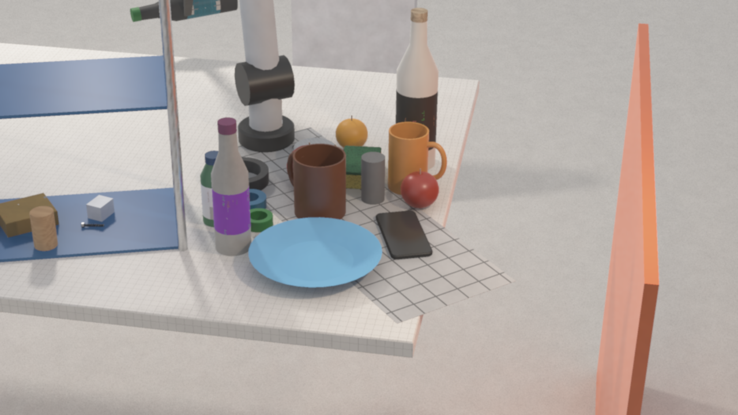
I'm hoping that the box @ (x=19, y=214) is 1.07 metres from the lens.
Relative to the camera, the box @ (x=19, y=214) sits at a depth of 2.13 metres.
